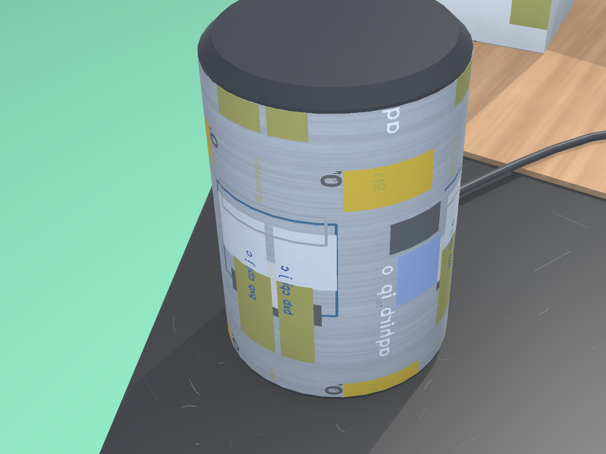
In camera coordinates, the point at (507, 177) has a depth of 0.369 m.
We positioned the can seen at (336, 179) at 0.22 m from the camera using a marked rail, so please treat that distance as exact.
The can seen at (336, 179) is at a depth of 0.22 m.
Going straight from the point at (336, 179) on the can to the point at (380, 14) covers 0.052 m.
